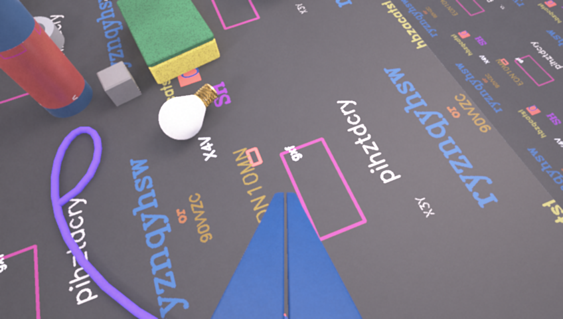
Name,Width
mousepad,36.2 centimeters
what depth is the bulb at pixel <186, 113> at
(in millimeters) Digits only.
304
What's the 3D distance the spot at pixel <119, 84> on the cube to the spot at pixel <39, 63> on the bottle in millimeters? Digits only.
62
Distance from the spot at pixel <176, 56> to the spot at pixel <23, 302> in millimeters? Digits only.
239
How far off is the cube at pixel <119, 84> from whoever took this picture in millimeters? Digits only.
336
